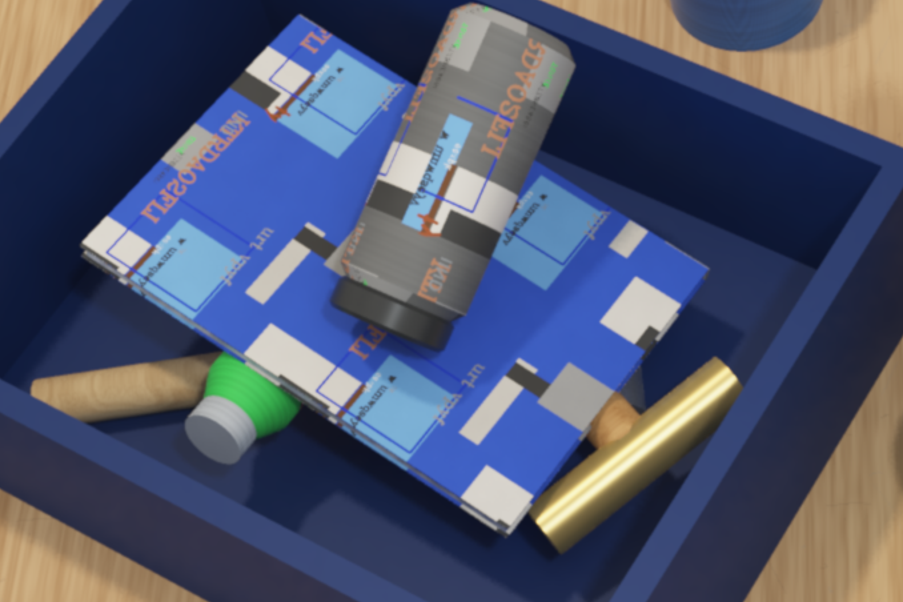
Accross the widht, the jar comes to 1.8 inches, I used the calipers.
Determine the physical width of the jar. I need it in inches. 1.8 inches.
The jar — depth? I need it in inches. ~33.5 inches.
